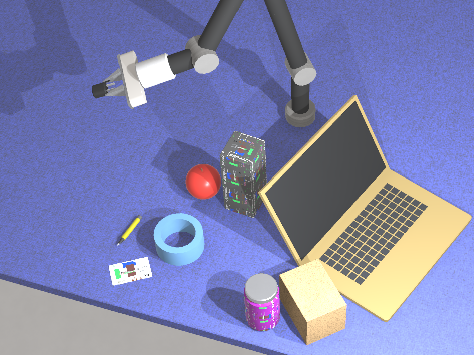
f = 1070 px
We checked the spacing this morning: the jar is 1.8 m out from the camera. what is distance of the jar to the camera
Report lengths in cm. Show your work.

Depth = 180.0 cm (as stated)
There's nothing to calculate: the depth is 180.0 cm.
